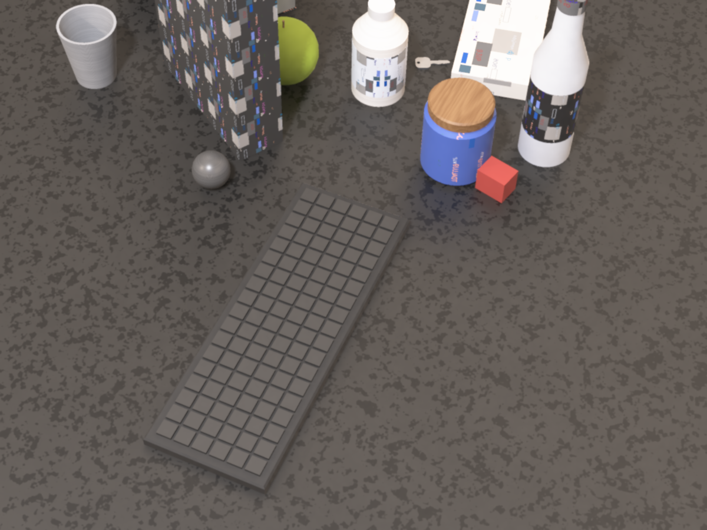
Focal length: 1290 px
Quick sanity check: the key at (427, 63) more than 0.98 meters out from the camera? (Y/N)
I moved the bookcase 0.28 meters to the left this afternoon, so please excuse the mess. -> Y
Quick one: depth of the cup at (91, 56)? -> 1.48 meters
